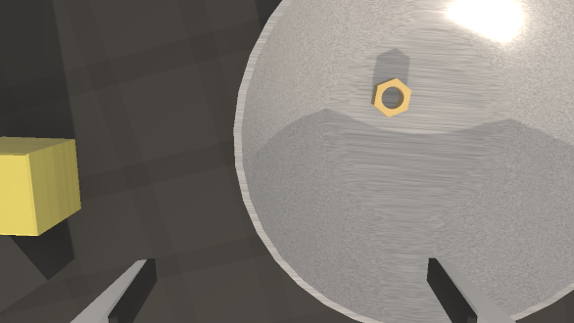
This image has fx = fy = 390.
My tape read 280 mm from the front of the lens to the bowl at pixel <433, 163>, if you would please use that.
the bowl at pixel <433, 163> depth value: 280 mm.
